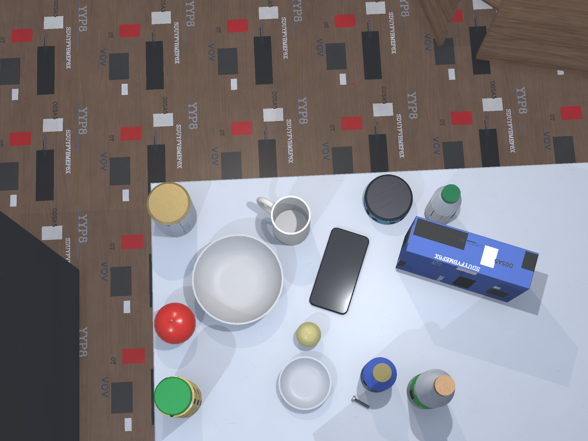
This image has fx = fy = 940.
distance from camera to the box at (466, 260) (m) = 1.5
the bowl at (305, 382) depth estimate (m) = 1.62
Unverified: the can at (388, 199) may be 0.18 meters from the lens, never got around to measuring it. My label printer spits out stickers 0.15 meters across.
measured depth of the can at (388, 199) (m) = 1.65
